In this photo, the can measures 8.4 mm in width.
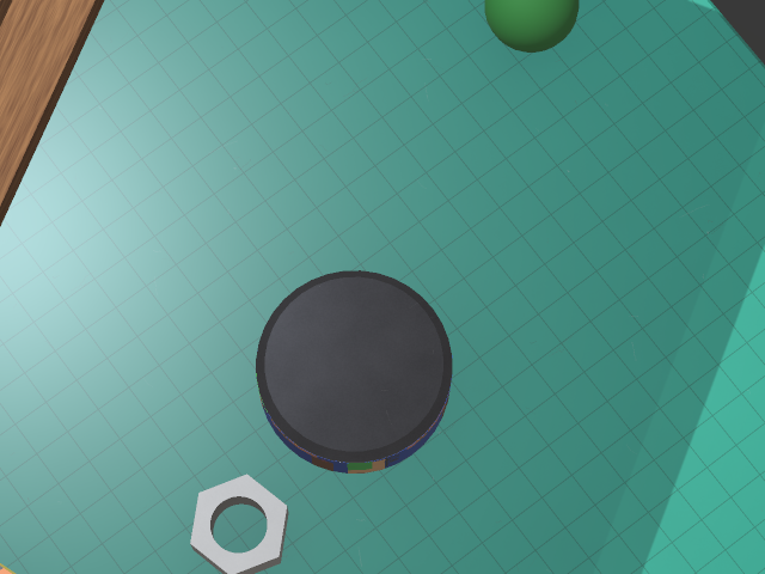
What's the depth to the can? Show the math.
8.4 mm can't be right, so I'll go by the picture.
Physical size ≈ 8.4 cm
Edges: (256, 371), (452, 371)
Size in pixels = 452 - 256 = 196 px
Focal length ≈ 2370 px
Distance = focal length * physical size / size in pixels = 2370 * 8.4 / 196 = 101.6 cm
